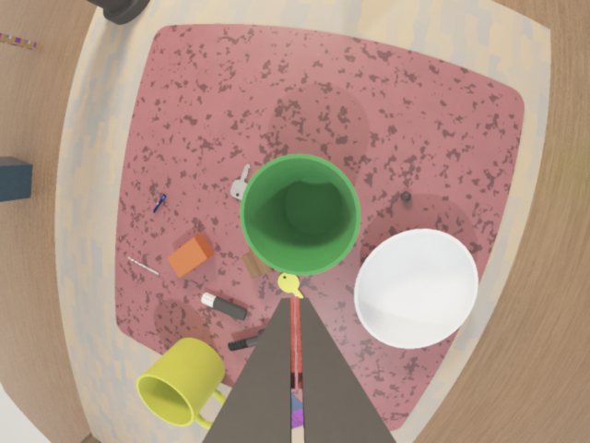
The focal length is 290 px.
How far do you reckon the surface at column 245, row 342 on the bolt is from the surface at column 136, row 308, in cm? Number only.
18
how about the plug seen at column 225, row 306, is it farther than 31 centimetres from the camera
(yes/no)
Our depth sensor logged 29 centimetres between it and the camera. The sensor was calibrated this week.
no
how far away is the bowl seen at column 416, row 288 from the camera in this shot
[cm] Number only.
25
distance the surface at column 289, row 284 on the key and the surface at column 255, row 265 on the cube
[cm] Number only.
4
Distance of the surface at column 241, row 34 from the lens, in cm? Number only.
25
